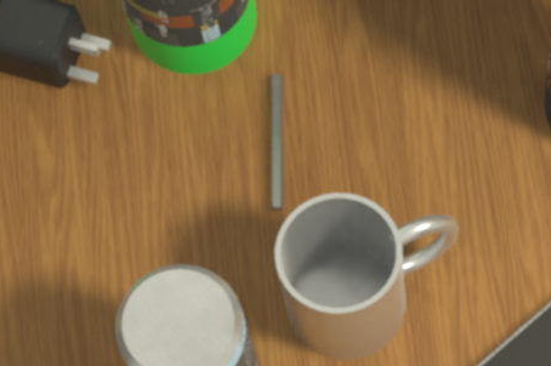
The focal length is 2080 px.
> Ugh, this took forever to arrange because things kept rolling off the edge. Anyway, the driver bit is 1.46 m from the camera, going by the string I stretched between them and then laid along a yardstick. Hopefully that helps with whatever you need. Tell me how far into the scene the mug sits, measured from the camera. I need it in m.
1.44
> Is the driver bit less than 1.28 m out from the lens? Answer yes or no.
no
